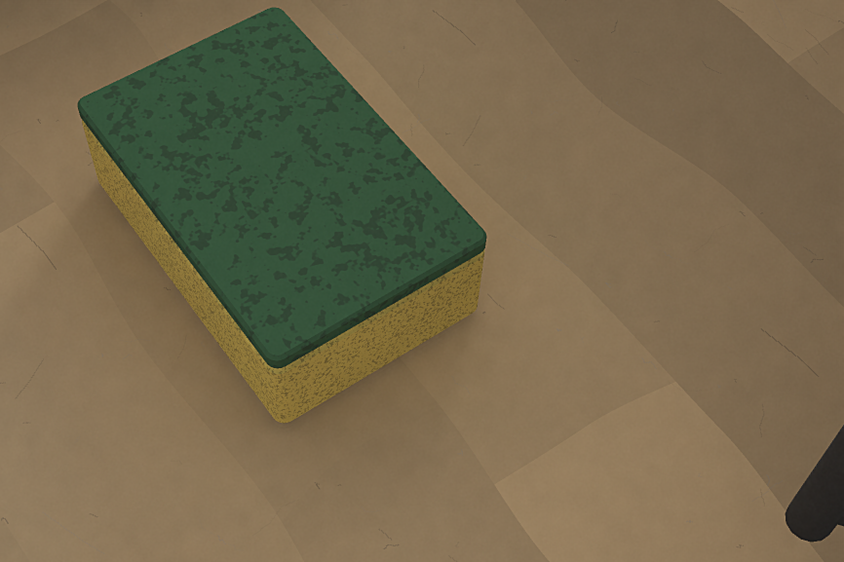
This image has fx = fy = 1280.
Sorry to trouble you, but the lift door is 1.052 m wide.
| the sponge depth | 0.359 m |
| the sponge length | 0.116 m |
